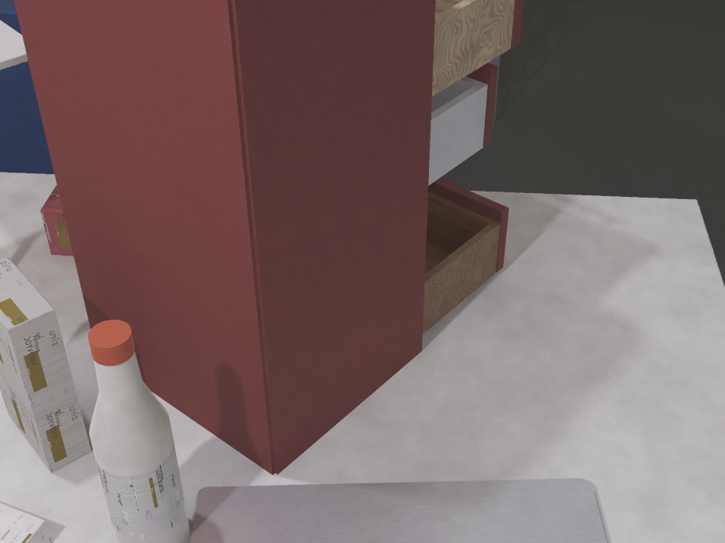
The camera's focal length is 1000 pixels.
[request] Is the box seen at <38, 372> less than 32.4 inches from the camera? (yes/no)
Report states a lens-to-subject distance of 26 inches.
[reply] yes
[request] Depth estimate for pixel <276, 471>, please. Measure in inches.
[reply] 27.9
